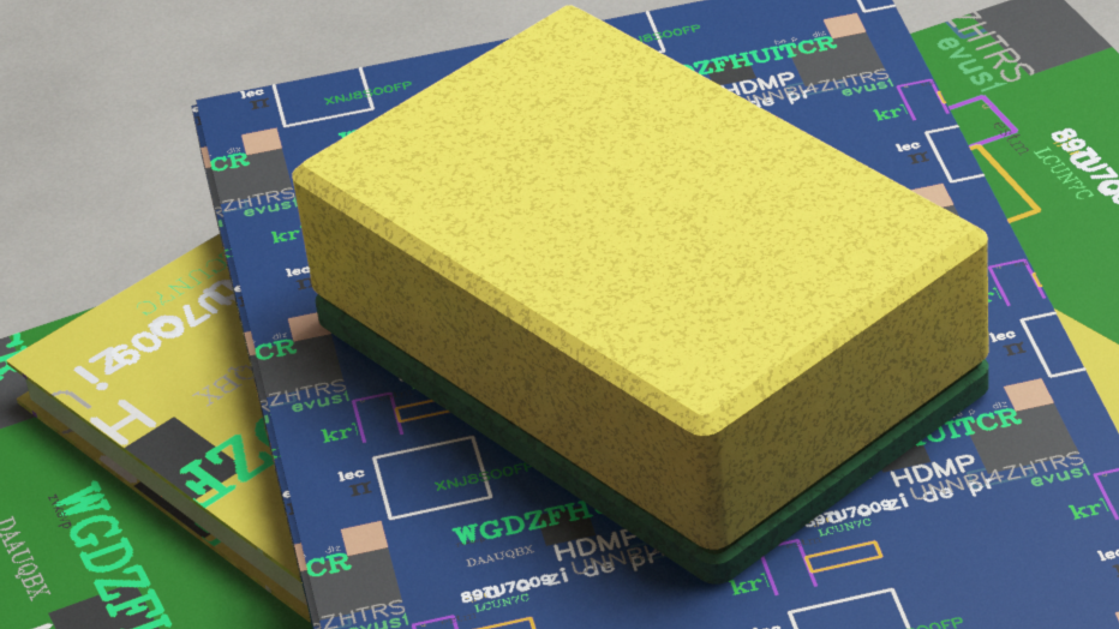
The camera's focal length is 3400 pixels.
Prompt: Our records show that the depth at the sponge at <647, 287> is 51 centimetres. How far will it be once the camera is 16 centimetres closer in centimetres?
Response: 35 centimetres

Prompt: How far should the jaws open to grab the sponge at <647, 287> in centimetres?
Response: 6.8 centimetres

